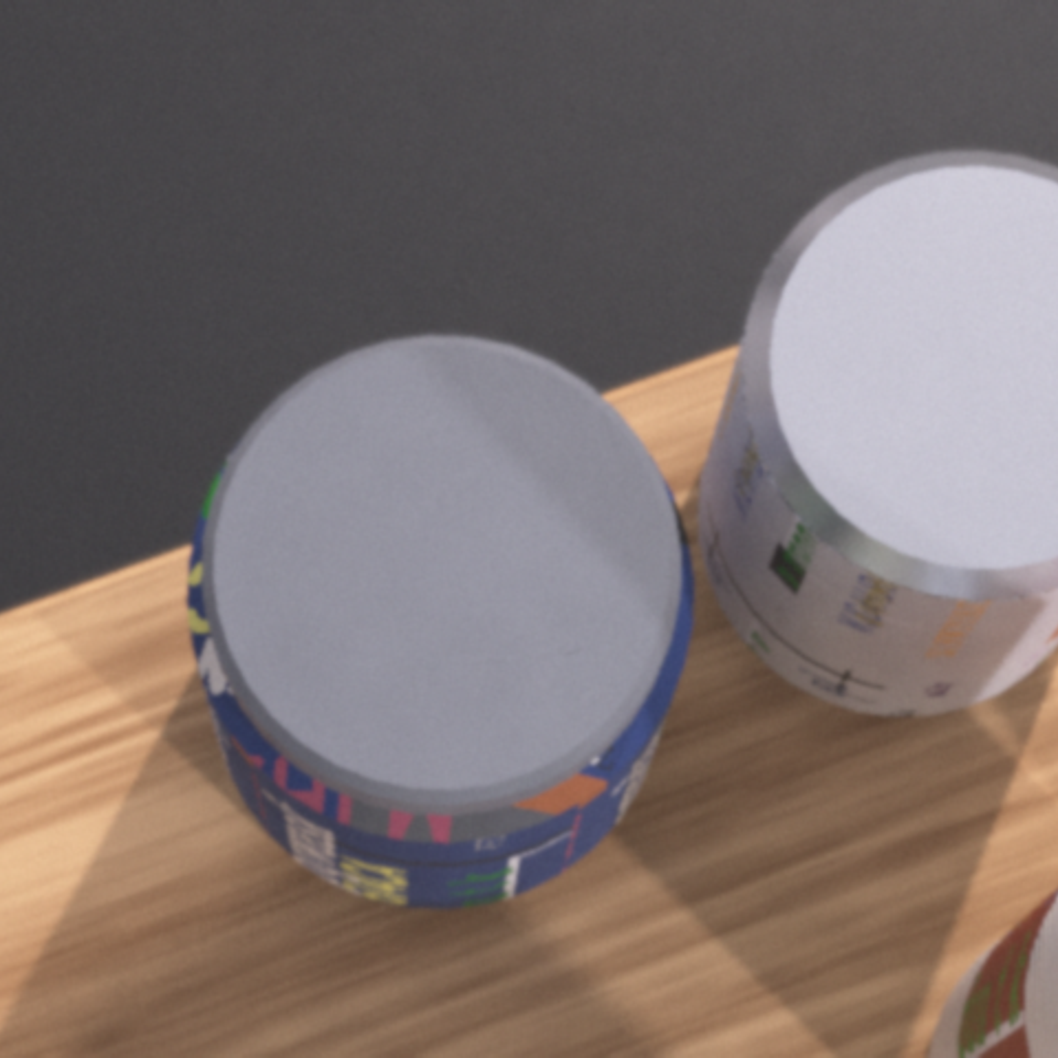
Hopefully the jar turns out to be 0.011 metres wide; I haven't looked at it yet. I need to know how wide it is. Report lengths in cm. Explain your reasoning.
Depth ≈ 63.0 cm
Endpoints: (203, 689), (689, 550)
Span in pixels = √((689 - 203)² + (689 - 550)²) = 505 px
Focal length ≈ 3960 px
Physical span = depth · span in pixels / focal length = 63.0 · 505 / 3960 = 8.0 cm
